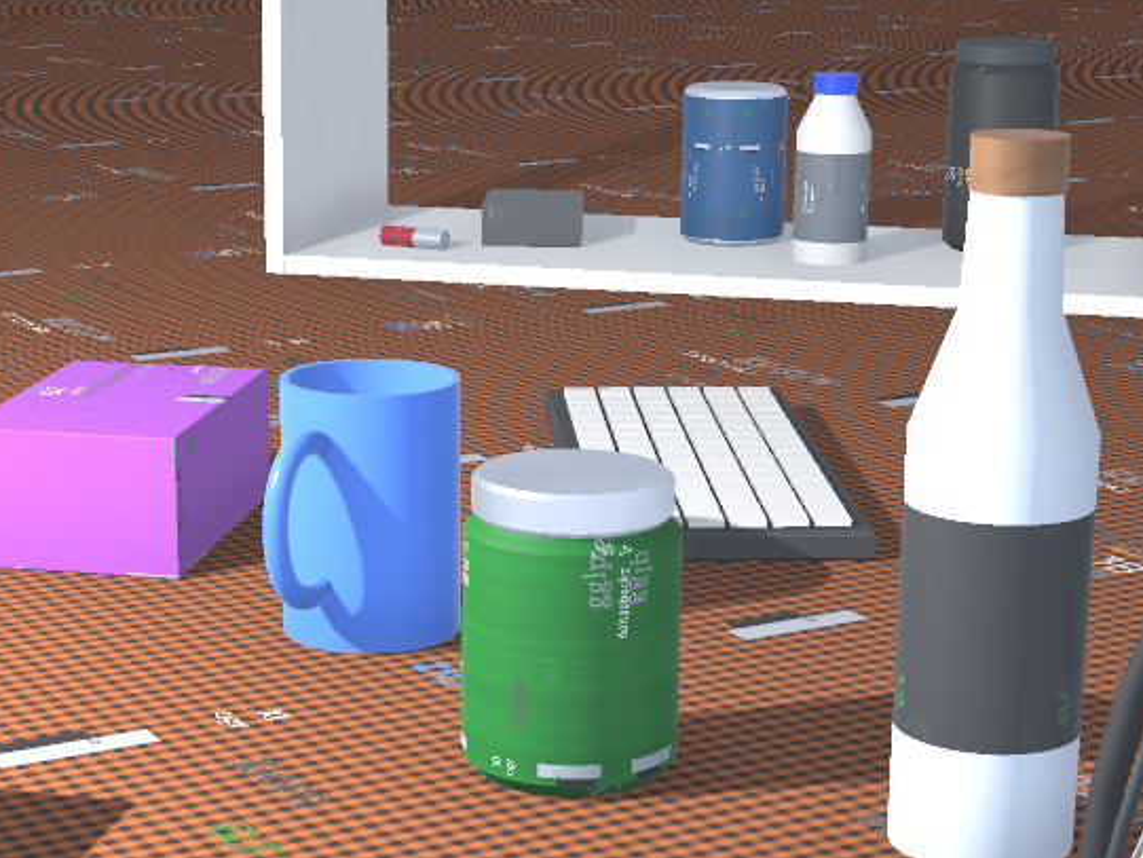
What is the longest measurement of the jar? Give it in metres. 0.12 m
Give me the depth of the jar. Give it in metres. 0.931 m
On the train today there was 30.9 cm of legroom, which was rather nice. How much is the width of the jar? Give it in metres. 0.073 m
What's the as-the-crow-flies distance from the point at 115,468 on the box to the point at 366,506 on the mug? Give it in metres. 0.158 m
